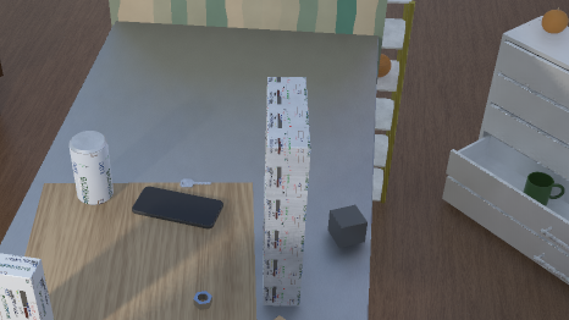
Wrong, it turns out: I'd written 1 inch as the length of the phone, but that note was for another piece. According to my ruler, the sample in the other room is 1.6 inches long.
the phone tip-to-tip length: 6 inches
